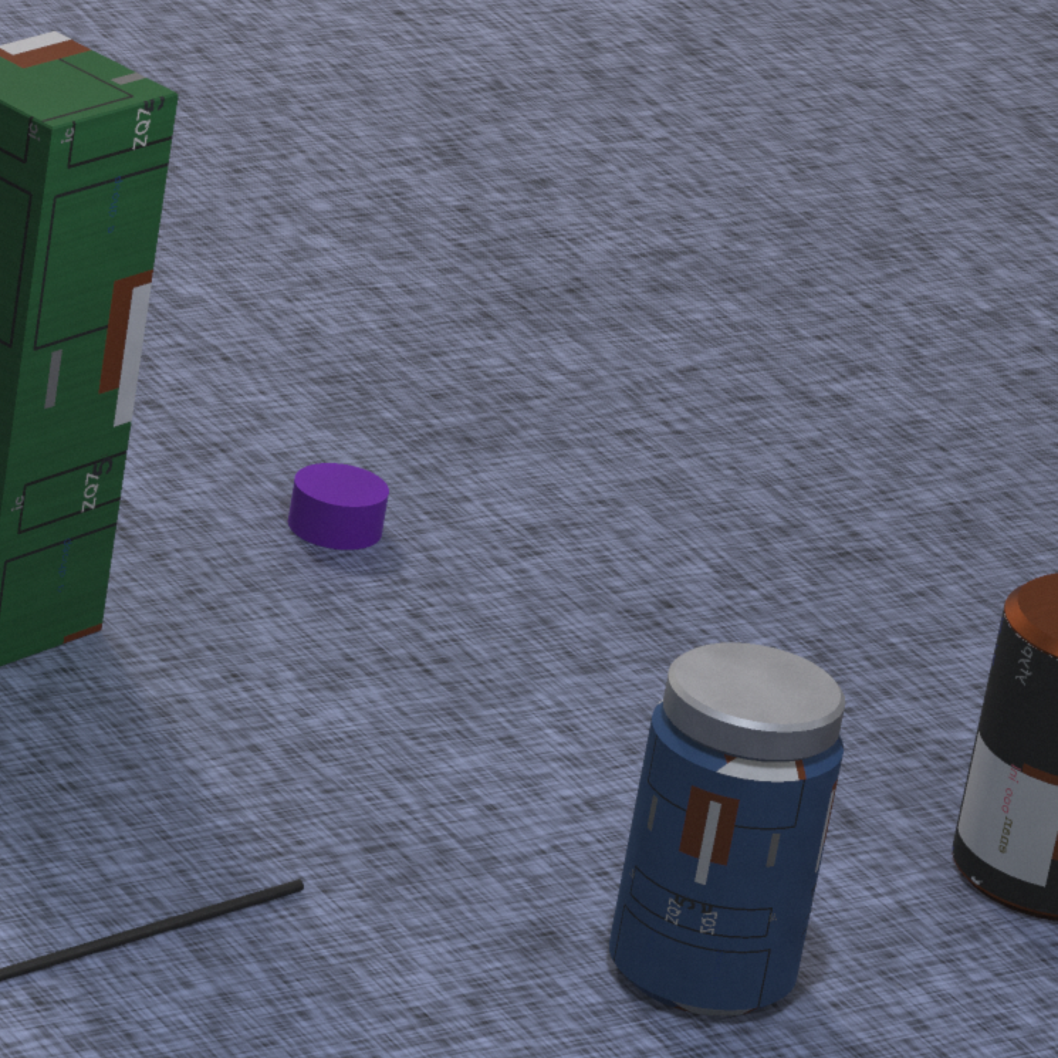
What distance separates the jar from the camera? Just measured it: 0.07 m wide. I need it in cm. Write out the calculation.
Actual span = 7.0 cm (your figure)
Edges: (634, 810), (822, 848)
Apparent span = sqrt((822 - 634)^2 + (848 - 810)^2) = 192 px
Focal length: about 6410 px
Distance from the camera = focal length * actual span / apparent span = 6410 * 7.0 / 192 = 233.7 cm
